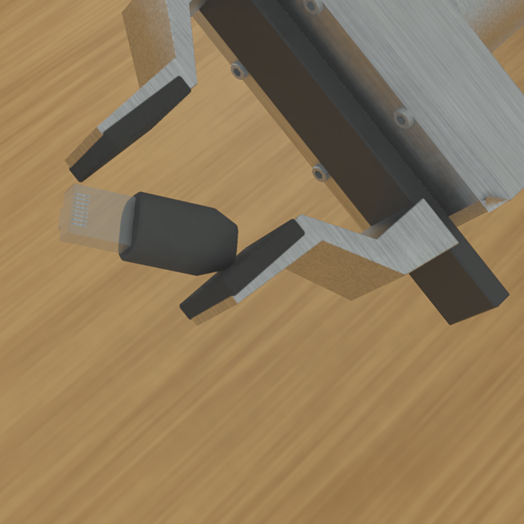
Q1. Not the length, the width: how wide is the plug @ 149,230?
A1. I'd estimate 0.016 m.

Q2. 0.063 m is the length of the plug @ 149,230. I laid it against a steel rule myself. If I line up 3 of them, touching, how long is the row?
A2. That comes to 0.189 m.

